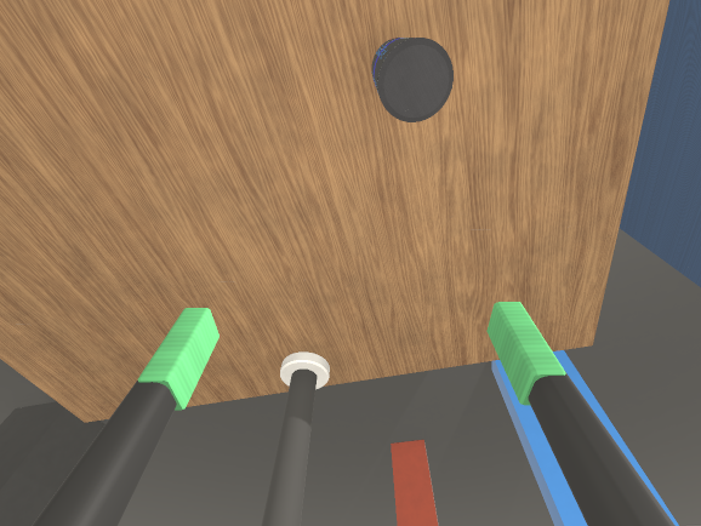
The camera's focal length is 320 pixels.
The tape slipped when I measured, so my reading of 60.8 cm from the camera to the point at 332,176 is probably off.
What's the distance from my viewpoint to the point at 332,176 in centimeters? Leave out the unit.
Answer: 39.9
